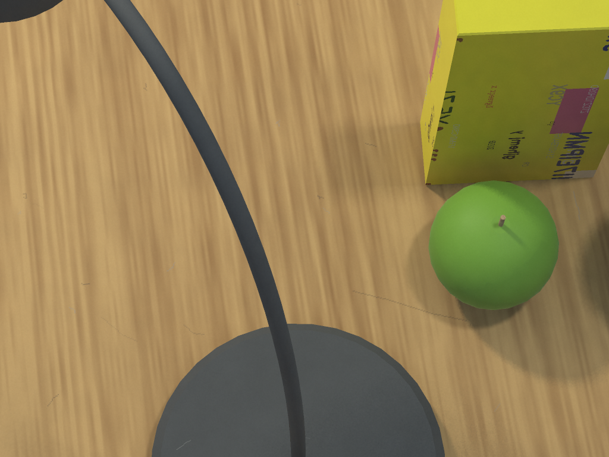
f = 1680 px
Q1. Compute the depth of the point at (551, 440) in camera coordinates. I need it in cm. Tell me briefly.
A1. Roughly 86.2 cm.

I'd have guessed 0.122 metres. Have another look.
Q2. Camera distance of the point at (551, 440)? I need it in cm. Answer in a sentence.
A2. Its depth is about 86.2 cm.

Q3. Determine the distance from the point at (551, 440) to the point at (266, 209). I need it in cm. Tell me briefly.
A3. About 19.4 cm.

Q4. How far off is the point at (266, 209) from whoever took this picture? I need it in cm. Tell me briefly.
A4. Close to 90.4 cm.

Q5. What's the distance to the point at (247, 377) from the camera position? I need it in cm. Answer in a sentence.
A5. Its depth is about 85.3 cm.

